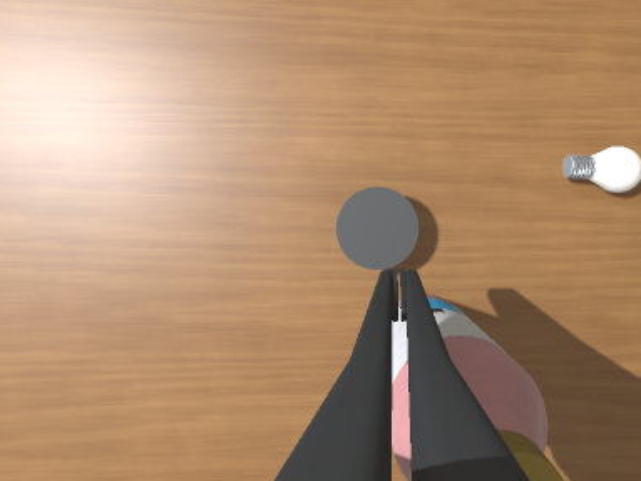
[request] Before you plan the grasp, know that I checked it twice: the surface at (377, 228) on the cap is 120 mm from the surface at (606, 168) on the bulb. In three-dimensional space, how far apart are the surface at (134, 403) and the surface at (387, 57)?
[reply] Straight line: 218 mm.
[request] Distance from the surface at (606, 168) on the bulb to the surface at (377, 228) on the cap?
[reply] It comes to 120 mm.
